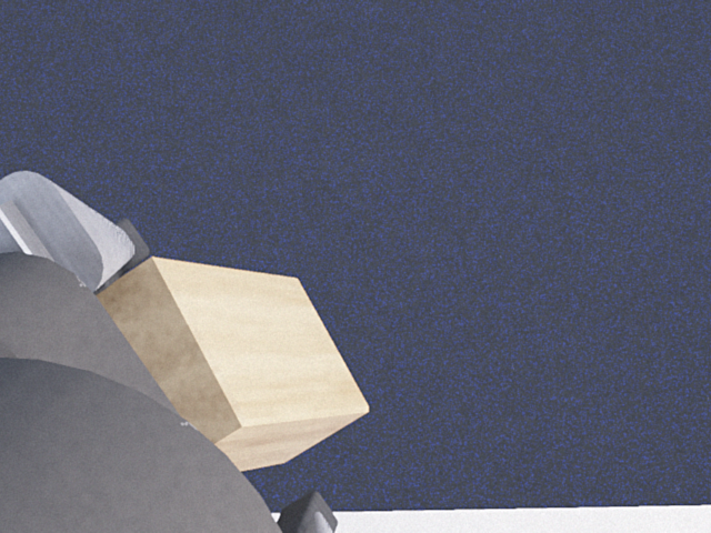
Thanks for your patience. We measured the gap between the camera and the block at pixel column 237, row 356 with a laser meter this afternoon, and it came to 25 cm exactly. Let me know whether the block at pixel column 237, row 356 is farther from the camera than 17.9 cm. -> yep
